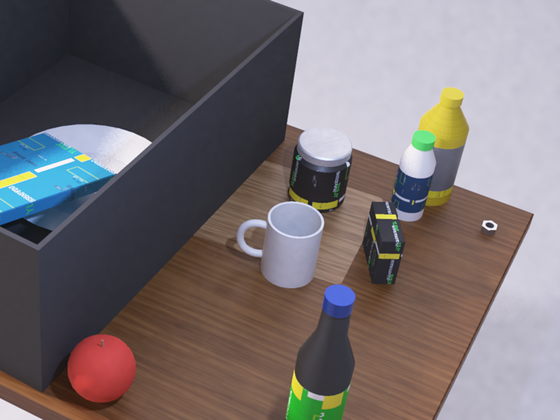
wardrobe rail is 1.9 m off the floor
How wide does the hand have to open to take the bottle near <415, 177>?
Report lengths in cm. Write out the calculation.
Distance from the camera: about 151.7 cm
Edge pixels: (398, 171), (431, 179)
Size in pixels = sqrt((431 - 398)^2 + (179 - 171)^2) = 34 px
Focal length: about 1120 px
Physical size = distance from the camera * size in pixels / focal length = 151.7 * 34 / 1120 = 4.6 cm
